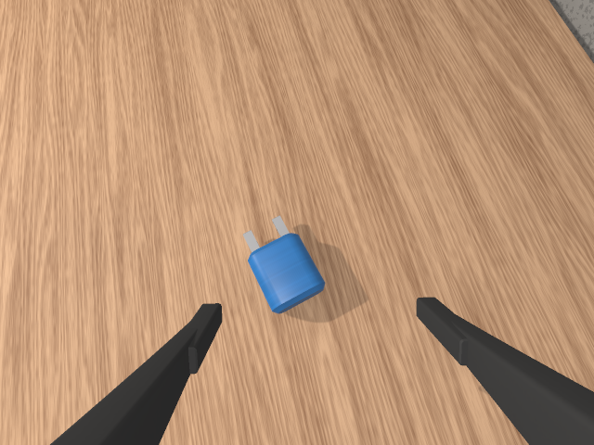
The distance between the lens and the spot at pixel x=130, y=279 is 239 mm.
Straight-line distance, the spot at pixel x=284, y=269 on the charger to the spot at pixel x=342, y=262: 44 mm.
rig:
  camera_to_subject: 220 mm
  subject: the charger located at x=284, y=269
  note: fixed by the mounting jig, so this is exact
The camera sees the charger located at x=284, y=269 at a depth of 220 mm.
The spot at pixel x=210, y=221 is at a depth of 258 mm.
